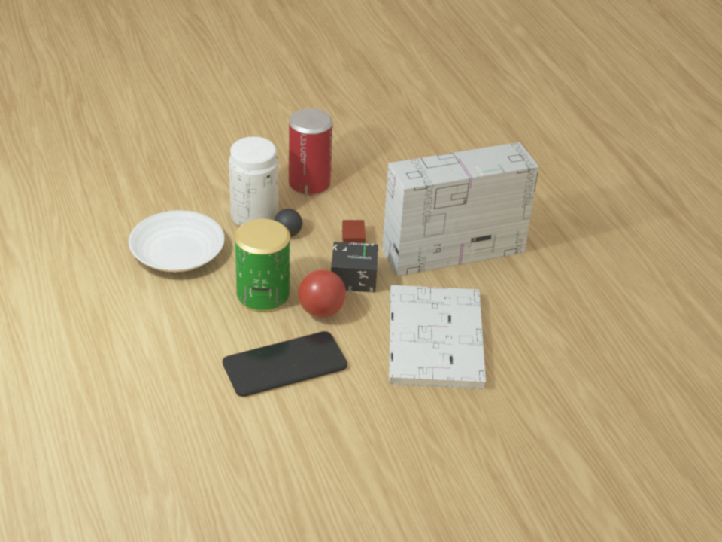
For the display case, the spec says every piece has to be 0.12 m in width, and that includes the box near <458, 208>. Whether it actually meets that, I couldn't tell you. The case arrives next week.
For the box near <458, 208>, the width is 0.21 m.
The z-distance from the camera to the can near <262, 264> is 1.6 m.
